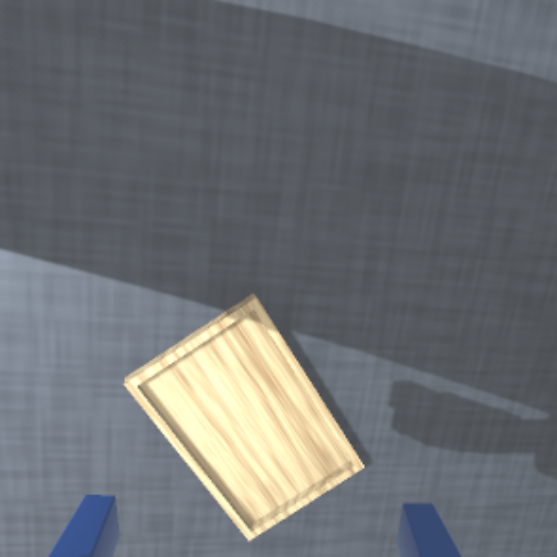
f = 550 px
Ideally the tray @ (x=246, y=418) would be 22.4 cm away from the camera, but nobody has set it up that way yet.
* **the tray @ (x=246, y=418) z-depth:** 30 cm
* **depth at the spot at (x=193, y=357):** 28.8 cm
